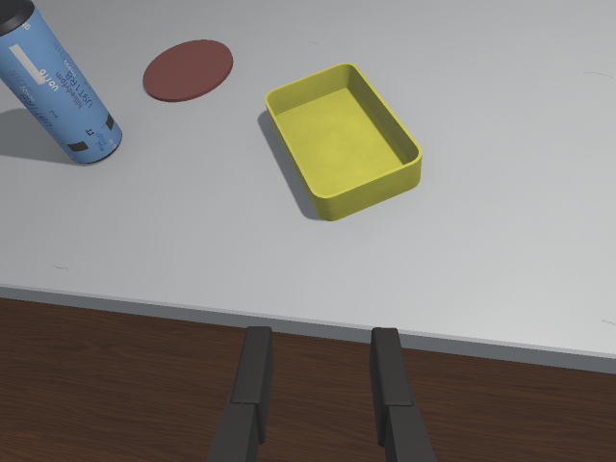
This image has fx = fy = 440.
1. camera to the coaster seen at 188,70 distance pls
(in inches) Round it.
18
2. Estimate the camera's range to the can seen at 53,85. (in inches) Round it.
13
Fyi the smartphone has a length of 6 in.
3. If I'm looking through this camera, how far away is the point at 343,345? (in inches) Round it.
40
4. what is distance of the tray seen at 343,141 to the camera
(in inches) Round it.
15
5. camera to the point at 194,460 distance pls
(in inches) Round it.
36
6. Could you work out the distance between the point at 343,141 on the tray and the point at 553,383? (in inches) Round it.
32
